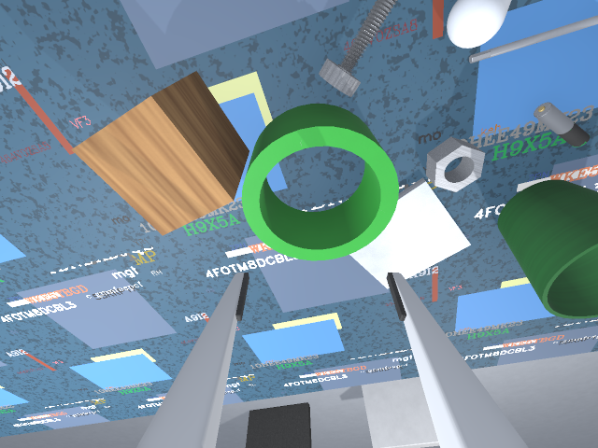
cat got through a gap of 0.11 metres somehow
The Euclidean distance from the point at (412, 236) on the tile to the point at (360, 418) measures 2.502 metres.
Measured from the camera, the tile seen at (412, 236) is 0.247 metres away.
